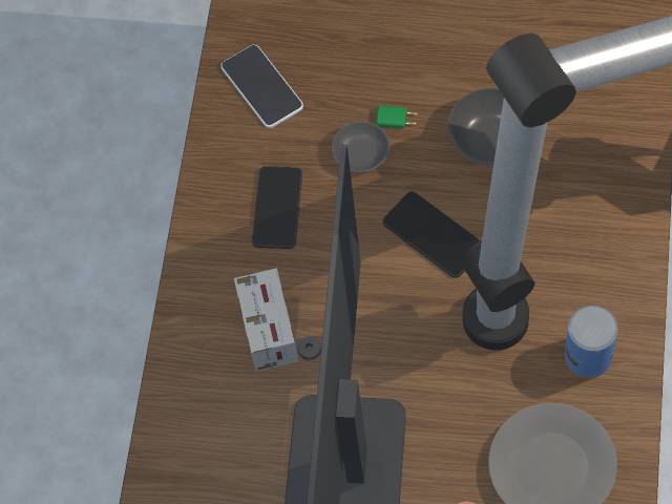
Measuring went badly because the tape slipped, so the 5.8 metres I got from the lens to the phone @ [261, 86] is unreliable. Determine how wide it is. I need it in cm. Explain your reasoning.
Depth ≈ 302.9 cm
Opposite edges: (245, 98), (278, 73)
Size in the image = sqrt((278 - 245)^2 + (98 - 73)^2) = 41 px
Focal length ≈ 1830 px
Actual size = depth * size in the image / focal length = 302.9 * 41 / 1830 = 6.8 cm
